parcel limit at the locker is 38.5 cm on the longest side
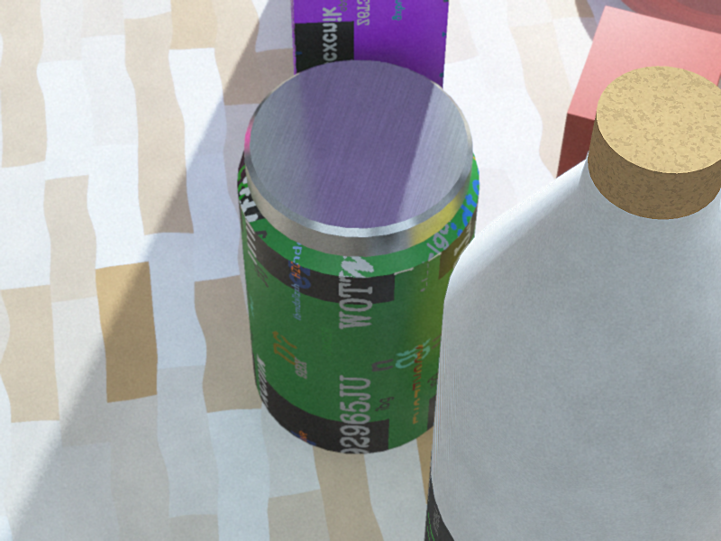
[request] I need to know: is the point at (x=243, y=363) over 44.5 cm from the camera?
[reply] yes
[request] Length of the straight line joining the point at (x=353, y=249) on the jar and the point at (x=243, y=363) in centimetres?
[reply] 15.1
